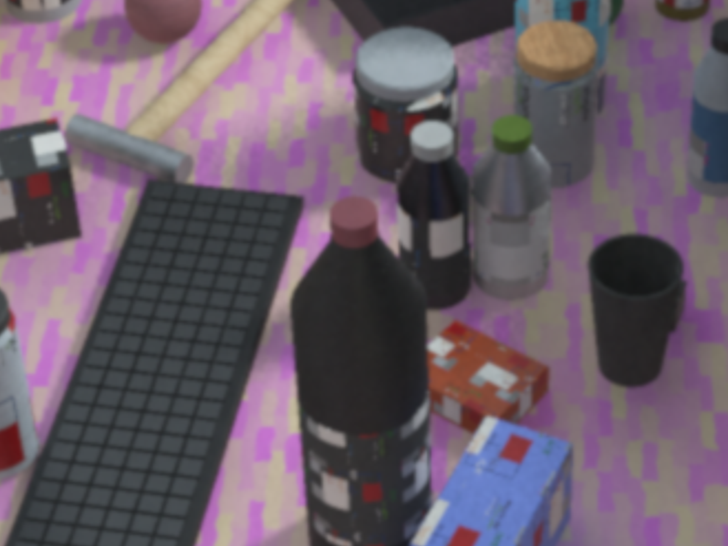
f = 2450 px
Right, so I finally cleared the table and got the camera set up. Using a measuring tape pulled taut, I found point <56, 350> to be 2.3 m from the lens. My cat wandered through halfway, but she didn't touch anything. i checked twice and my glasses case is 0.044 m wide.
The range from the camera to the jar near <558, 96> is 2.3 m.
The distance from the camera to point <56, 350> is 2.3 m.
